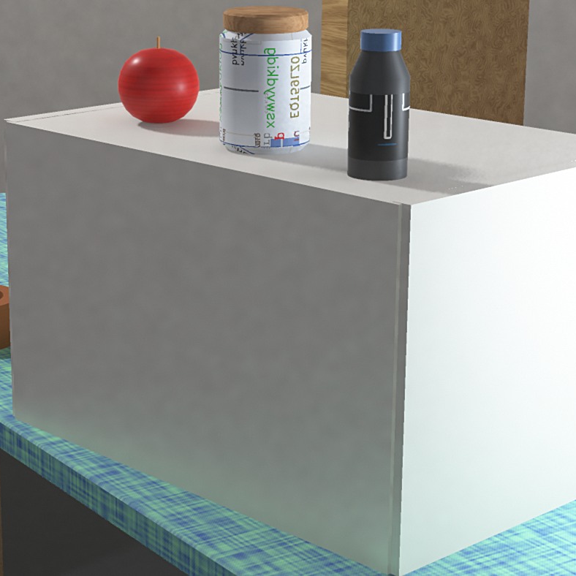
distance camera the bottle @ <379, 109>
125 cm
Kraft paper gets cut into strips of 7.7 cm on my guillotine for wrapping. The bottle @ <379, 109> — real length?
11 cm
